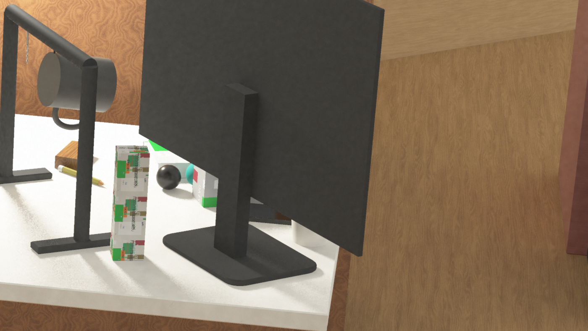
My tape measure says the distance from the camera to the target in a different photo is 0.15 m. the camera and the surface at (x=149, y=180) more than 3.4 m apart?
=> Yes.
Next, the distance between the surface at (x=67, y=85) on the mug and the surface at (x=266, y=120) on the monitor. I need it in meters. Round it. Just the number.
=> 0.3
